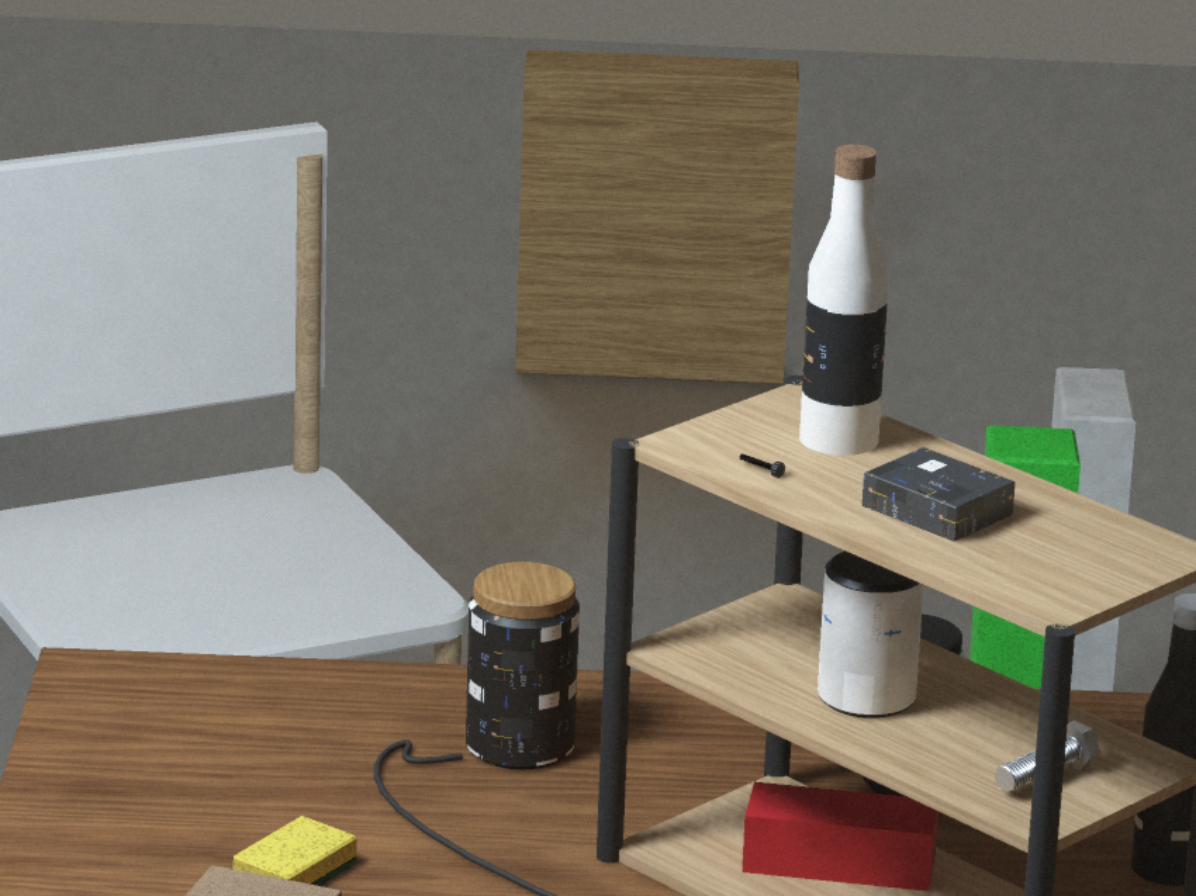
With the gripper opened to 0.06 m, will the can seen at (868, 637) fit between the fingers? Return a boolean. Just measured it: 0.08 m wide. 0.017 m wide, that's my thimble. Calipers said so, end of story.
False
